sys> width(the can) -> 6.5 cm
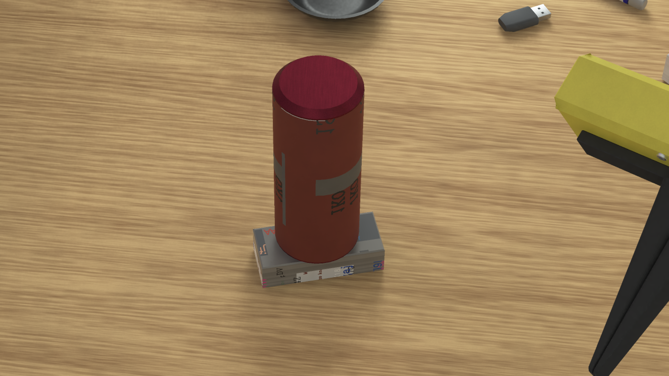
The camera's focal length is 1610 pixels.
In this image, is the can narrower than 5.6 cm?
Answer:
no
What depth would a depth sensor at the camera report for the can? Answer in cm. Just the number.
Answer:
116.1
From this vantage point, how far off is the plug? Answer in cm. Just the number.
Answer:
148
